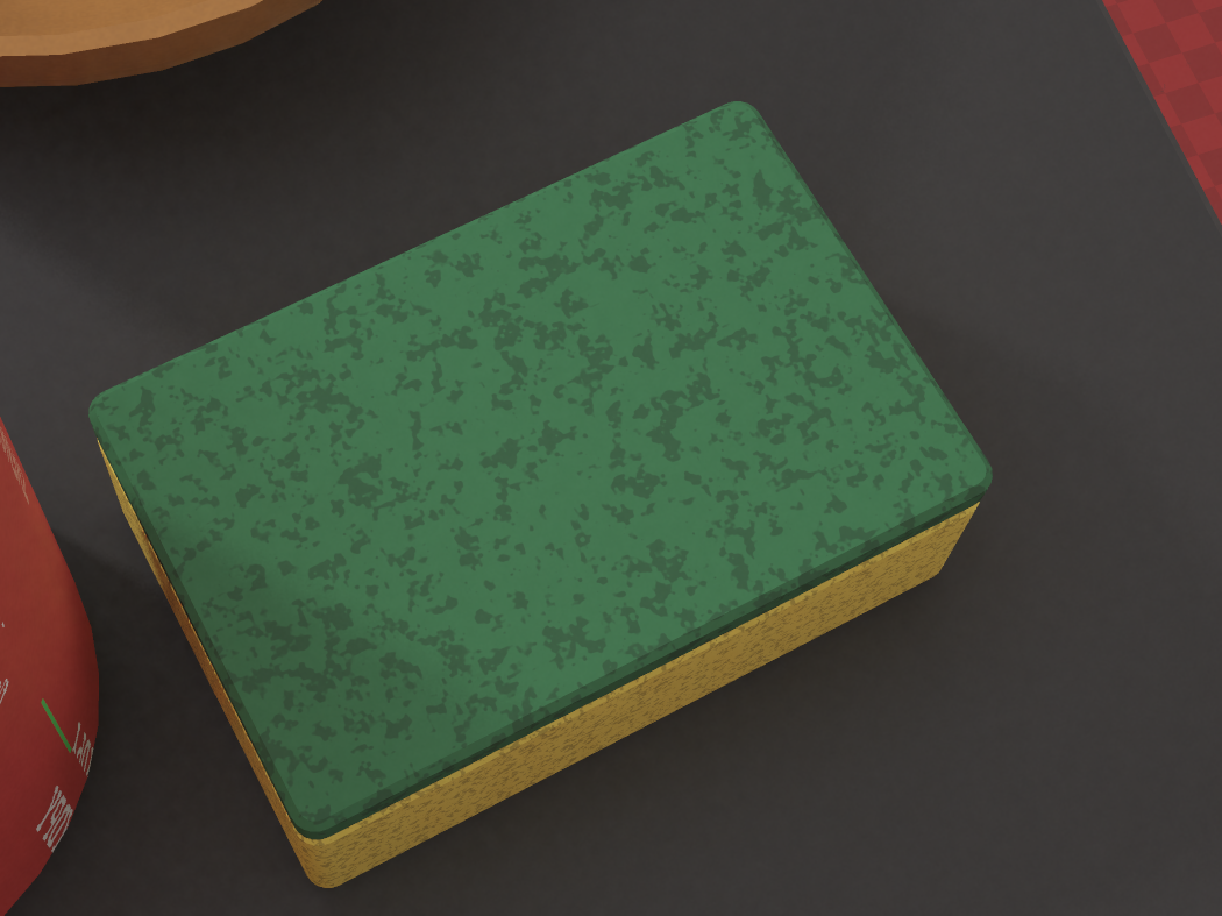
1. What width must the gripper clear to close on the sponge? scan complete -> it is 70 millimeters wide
70 millimeters
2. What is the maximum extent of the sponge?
about 99 millimeters
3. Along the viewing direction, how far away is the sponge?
about 292 millimeters
